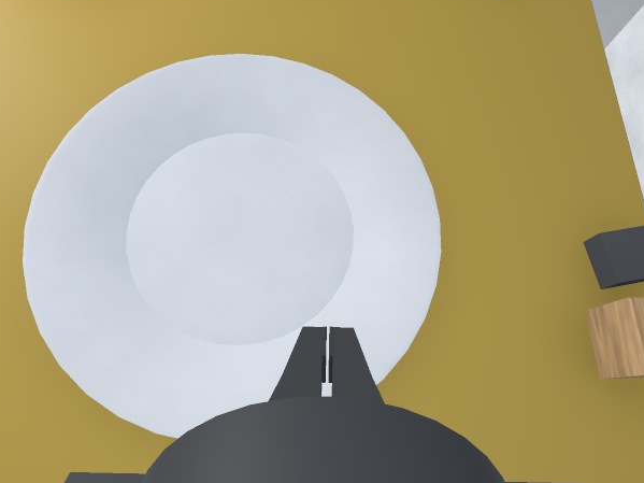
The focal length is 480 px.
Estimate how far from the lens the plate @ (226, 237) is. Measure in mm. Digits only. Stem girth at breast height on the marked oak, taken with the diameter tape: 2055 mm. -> 290
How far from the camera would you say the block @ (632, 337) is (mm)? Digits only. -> 253
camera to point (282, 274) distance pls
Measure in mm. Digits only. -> 285
